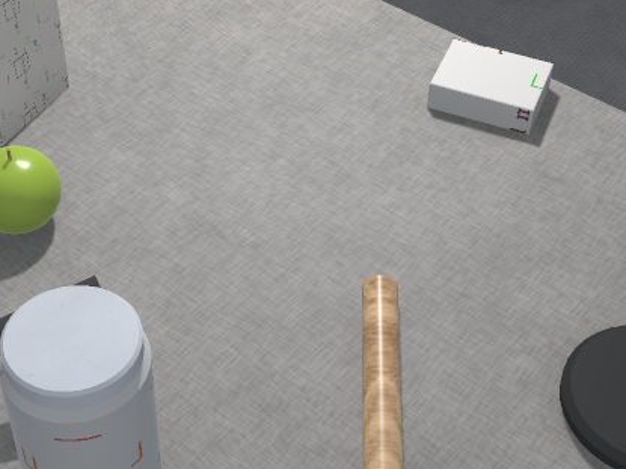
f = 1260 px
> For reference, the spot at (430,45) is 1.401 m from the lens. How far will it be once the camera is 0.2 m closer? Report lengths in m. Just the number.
1.201
